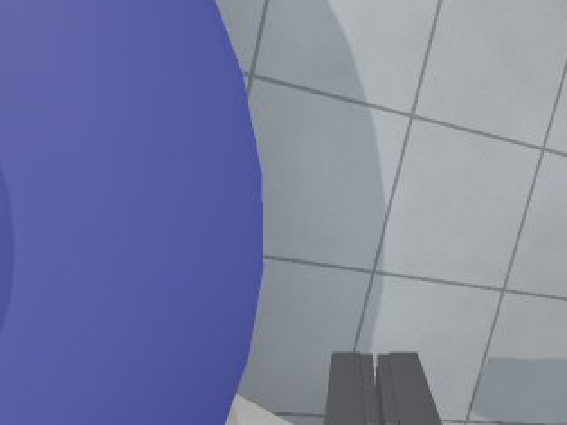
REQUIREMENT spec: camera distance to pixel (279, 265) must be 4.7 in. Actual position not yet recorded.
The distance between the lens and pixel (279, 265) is 5.7 in.
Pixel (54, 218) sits 4.8 in from the camera.
